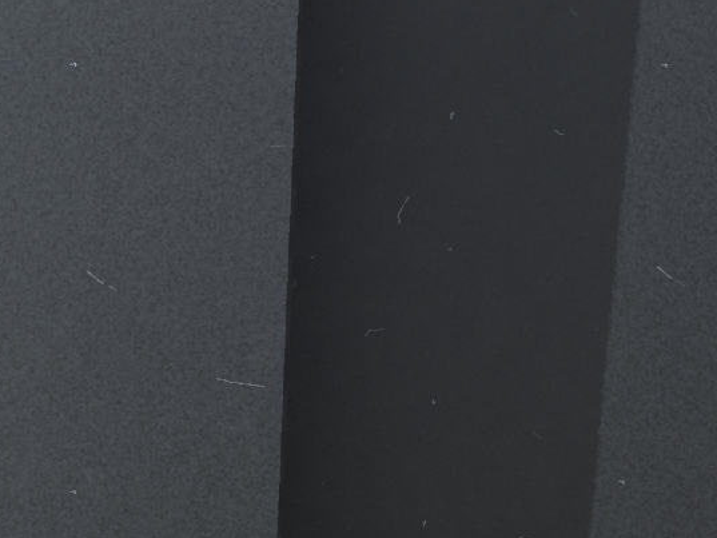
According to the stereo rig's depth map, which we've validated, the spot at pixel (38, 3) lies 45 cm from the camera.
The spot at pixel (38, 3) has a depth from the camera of 45 cm.
